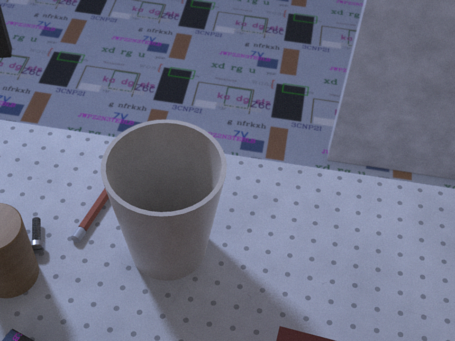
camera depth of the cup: 45.5 cm
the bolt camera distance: 45.9 cm
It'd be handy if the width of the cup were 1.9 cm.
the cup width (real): 7.1 cm
